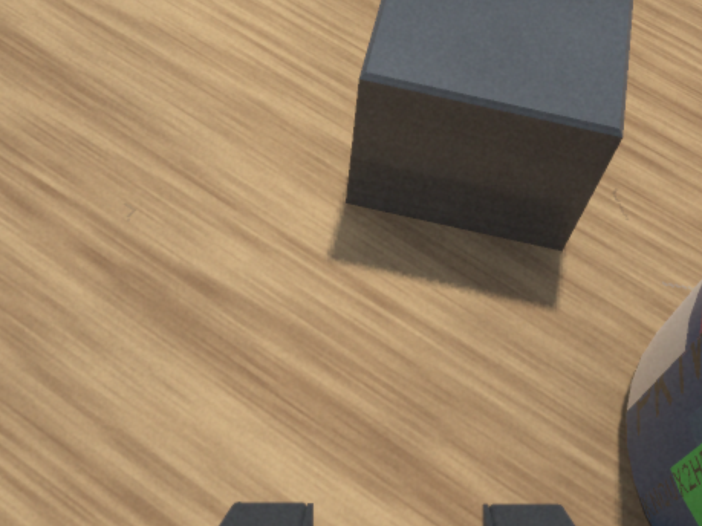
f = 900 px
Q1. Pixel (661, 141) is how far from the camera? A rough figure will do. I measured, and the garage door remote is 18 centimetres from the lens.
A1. 21 centimetres.

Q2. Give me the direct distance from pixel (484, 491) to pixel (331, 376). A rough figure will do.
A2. 4 centimetres.

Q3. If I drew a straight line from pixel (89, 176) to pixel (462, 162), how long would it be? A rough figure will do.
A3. 8 centimetres.

